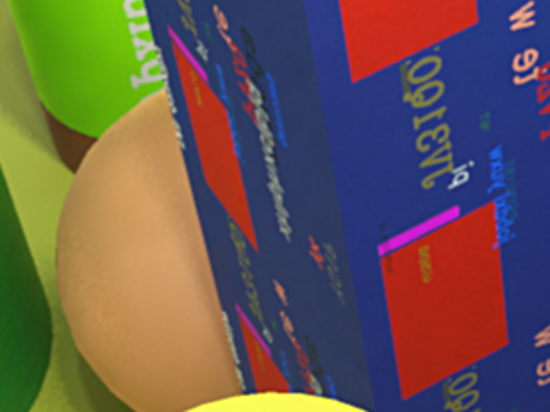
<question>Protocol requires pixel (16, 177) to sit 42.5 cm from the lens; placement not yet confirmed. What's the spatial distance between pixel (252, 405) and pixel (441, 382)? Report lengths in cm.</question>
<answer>7.3</answer>
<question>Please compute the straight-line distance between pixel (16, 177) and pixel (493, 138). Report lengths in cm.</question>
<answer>19</answer>
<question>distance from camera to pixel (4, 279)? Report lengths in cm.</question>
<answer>34</answer>
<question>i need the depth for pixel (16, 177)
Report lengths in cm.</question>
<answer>39.3</answer>
